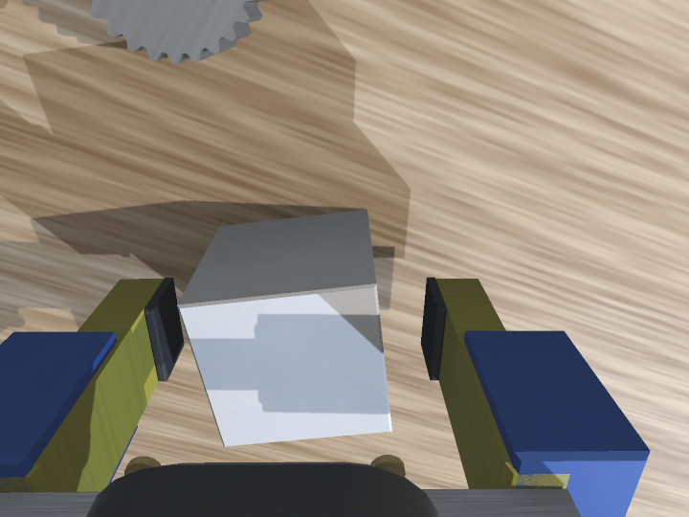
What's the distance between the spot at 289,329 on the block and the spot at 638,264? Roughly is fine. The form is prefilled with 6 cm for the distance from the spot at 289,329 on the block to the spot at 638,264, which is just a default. 11 cm
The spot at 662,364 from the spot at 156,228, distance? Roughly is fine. 17 cm
